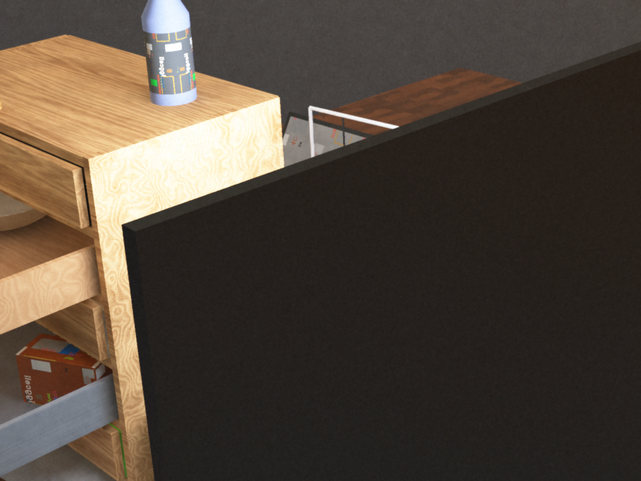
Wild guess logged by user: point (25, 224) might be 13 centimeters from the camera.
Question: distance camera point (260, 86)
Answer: approximately 436 centimeters

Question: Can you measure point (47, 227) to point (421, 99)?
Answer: approximately 153 centimeters

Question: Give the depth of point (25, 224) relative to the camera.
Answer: approximately 162 centimeters

